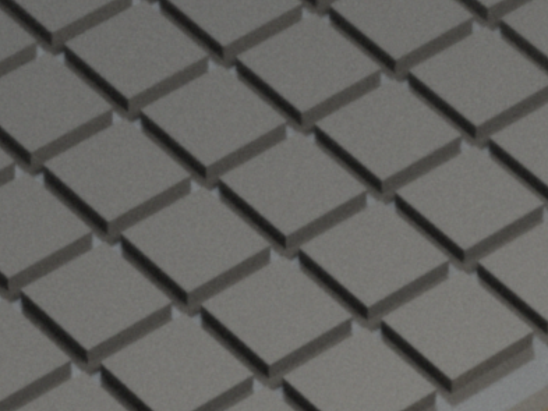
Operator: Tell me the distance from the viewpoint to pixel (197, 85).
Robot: I'd say 86.4 cm.
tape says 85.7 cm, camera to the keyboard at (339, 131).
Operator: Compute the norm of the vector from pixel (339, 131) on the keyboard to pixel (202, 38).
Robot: 3.1 cm
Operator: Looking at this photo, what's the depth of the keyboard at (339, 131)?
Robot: According to the information above, 85.7 cm.
